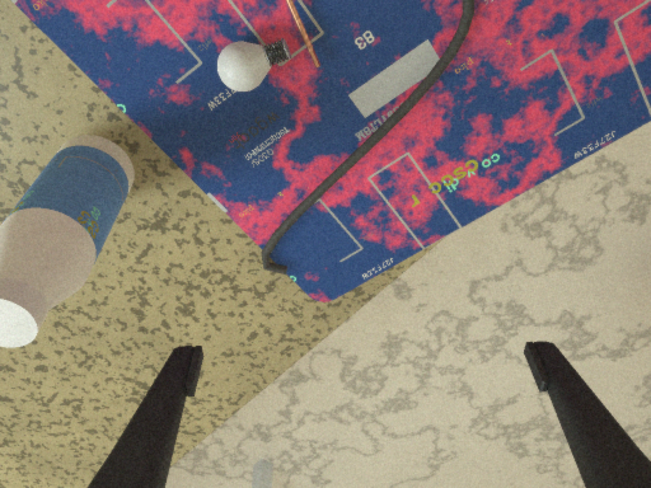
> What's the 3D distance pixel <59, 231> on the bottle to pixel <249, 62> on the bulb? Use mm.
130 mm
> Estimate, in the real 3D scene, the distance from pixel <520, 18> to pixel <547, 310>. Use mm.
1520 mm
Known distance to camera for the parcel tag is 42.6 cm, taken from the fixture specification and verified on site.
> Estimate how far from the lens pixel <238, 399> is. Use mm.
499 mm
